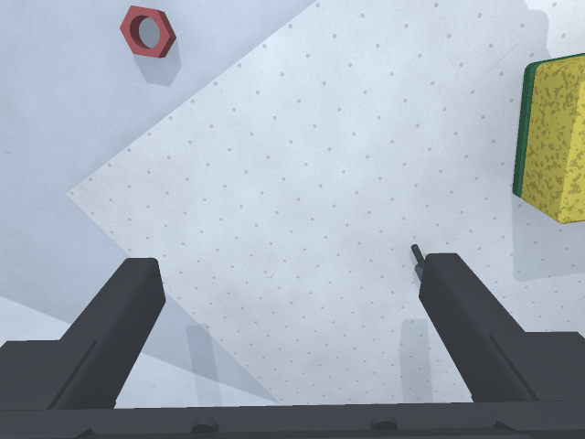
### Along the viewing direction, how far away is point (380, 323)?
~19.8 centimetres

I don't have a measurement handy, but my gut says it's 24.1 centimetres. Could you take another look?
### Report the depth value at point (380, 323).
~19.8 centimetres

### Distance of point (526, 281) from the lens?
~18.5 centimetres

